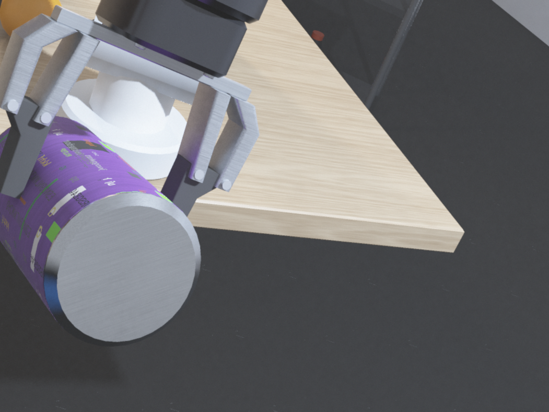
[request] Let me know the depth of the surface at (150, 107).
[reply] 1043 millimetres
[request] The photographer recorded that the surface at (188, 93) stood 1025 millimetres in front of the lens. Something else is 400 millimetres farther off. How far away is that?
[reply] 1425 millimetres
